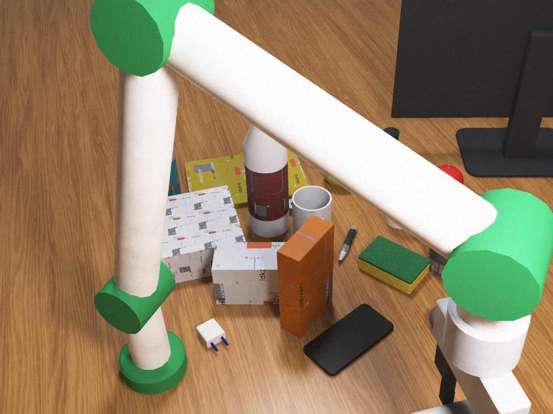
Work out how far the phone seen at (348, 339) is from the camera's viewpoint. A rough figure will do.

1.01 m

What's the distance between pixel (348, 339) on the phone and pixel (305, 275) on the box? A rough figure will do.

0.14 m

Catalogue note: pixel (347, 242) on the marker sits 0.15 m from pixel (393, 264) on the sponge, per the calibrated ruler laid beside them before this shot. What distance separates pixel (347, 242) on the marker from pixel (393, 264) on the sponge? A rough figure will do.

0.15 m

